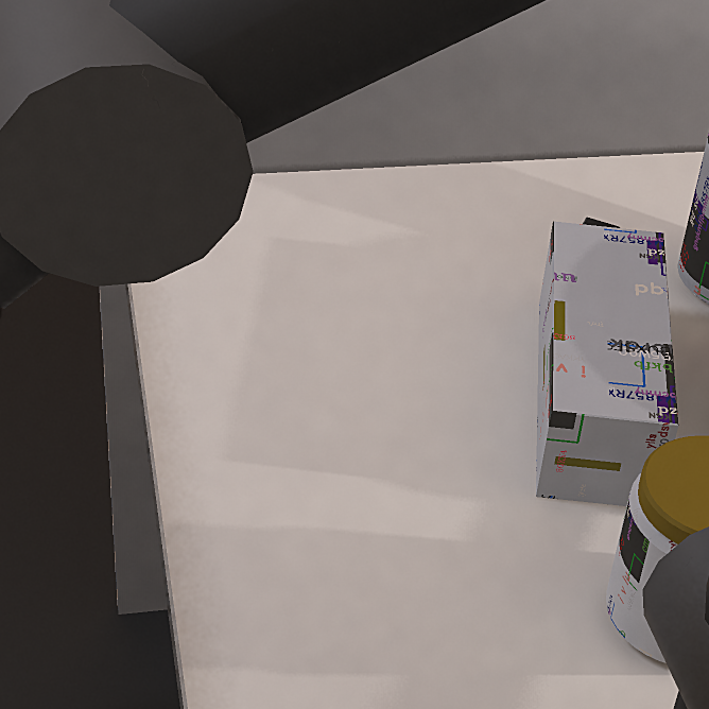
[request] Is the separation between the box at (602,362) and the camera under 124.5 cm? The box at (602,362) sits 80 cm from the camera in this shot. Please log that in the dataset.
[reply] Yes
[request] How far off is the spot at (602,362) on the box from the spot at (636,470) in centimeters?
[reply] 5.5 cm
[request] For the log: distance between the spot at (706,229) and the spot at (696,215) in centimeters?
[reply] 1.1 cm
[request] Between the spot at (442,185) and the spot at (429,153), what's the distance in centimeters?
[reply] 16.4 cm
